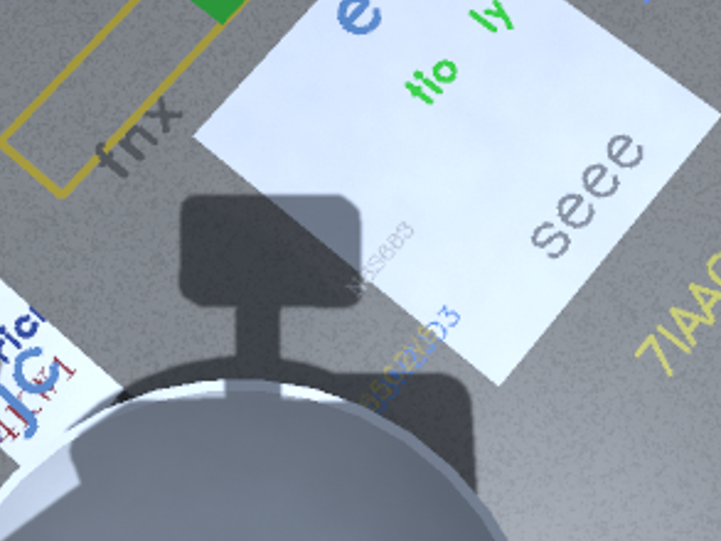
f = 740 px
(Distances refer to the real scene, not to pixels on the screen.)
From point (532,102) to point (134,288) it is 16.4 cm.
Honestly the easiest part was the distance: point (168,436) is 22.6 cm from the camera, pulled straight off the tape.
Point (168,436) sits 22.6 cm from the camera.
